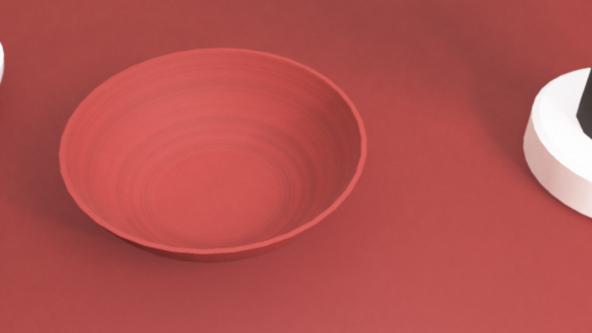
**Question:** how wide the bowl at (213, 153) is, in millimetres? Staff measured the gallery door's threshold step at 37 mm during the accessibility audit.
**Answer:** ~180 mm

